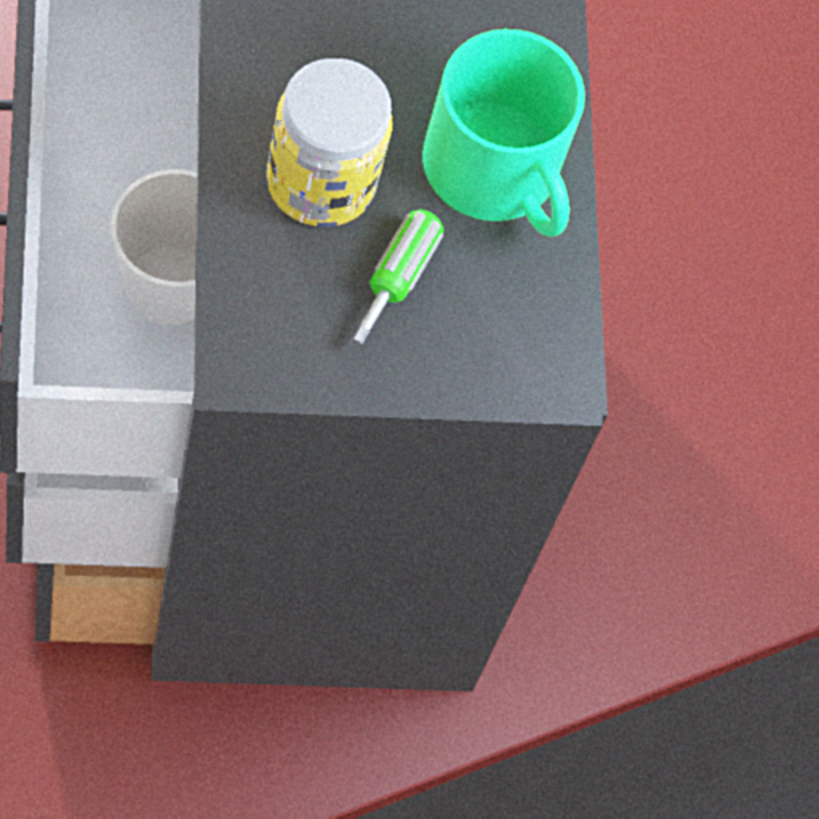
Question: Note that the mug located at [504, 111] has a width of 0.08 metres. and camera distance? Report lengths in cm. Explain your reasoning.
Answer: Actual size ≈ 8.0 cm (as stated)
Opposite edges: (435, 108), (568, 142)
Apparent size = √((568 − 435)² + (142 − 108)²) = 137 px
Focal length ≈ 2820 px
Distance = focal length × actual size ÷ apparent size = 2820 × 8.0 ÷ 137 = 164.7 cm
